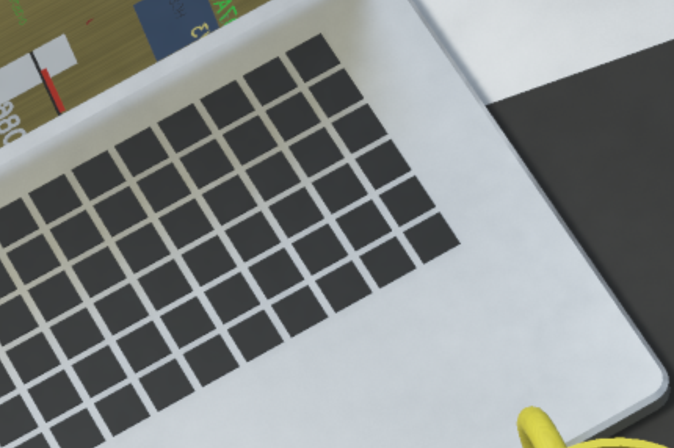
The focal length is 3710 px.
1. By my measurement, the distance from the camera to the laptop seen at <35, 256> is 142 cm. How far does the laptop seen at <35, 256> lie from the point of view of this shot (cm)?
142 cm
